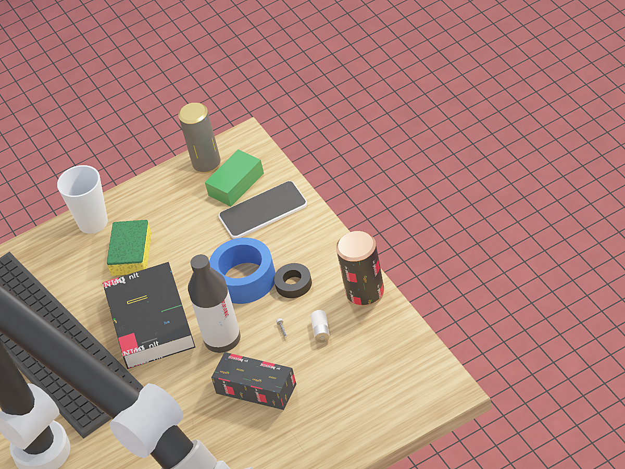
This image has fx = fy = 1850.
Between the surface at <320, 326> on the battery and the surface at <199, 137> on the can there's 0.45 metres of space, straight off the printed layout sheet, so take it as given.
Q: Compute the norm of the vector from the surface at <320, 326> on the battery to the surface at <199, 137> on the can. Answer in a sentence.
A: Taking depth into account, the surface at <320, 326> on the battery and the surface at <199, 137> on the can are 0.45 metres apart.
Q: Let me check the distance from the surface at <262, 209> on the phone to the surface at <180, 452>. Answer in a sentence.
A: A straight line from the surface at <262, 209> on the phone to the surface at <180, 452> would be 0.76 metres long.
